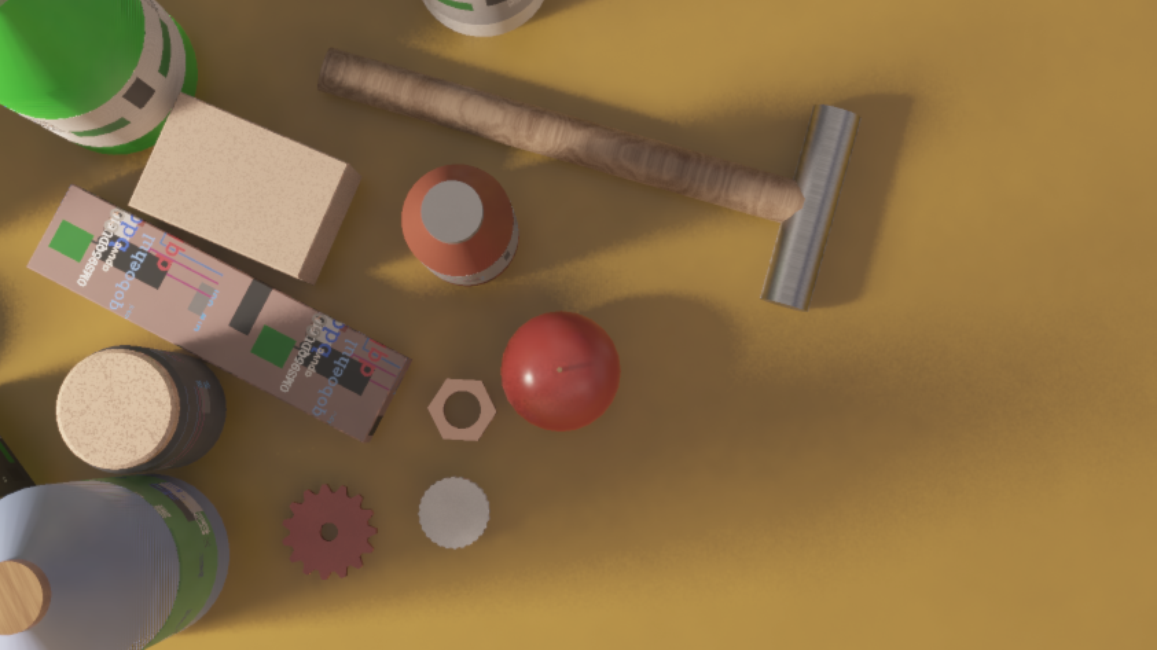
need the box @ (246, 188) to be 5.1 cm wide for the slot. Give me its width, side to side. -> 6.5 cm
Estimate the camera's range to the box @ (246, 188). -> 124 cm
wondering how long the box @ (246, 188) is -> 10.5 cm
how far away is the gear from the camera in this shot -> 127.8 cm
